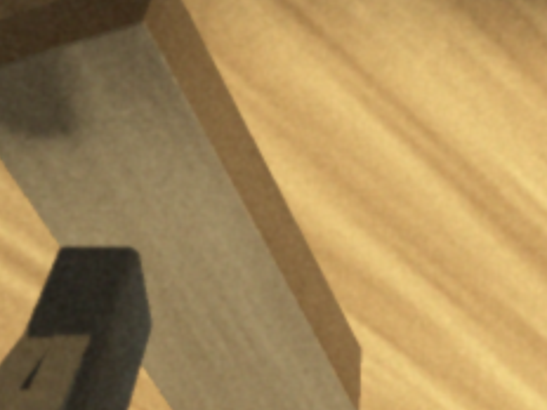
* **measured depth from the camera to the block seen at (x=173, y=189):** 140 millimeters
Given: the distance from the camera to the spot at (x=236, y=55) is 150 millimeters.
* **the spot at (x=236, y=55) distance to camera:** 150 millimeters
